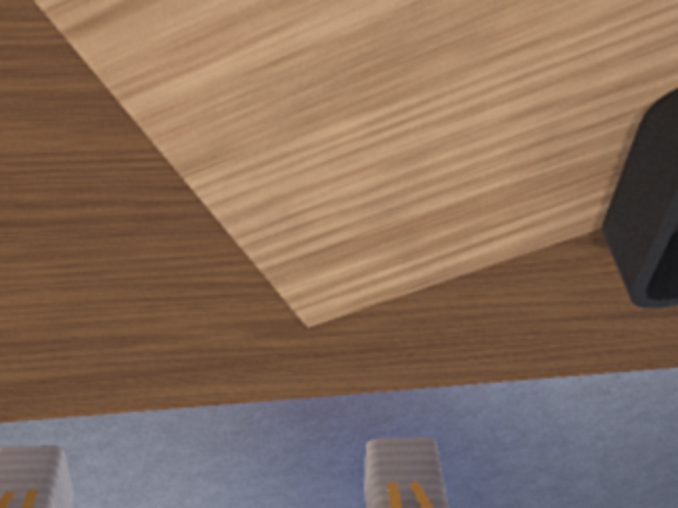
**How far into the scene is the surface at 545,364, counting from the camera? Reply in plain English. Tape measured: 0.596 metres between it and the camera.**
You said it's 0.596 metres.

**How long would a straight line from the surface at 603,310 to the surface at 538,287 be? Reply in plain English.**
0.056 metres

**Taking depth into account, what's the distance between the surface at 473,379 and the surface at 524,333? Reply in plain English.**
It comes to 0.054 metres.

